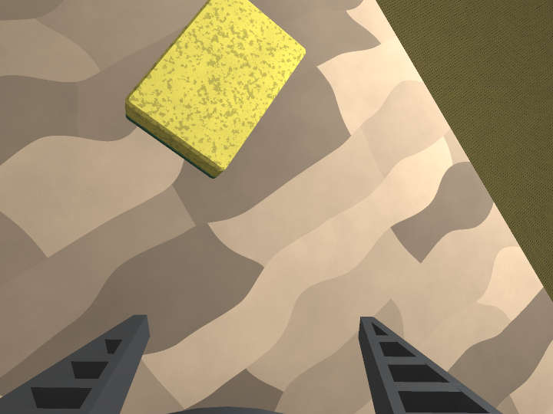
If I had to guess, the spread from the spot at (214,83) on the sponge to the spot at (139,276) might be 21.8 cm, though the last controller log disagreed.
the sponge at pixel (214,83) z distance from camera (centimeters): 25.2
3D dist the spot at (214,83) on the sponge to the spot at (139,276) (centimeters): 13.3
